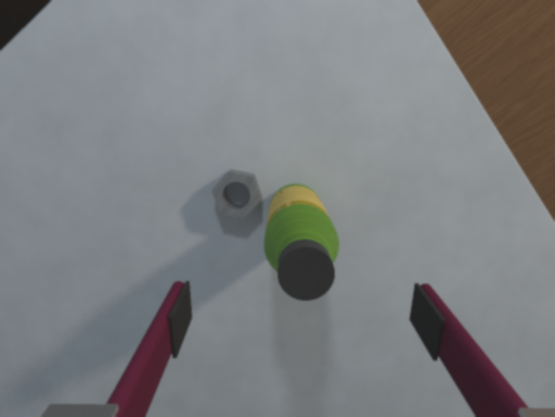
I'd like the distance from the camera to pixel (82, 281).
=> 34.6cm.
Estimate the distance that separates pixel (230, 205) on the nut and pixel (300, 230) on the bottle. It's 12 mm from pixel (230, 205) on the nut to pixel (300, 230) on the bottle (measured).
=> I think there's been a mix-up: it looks like 12.5cm, not 12 mm.
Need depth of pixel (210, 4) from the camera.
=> 28.8cm.
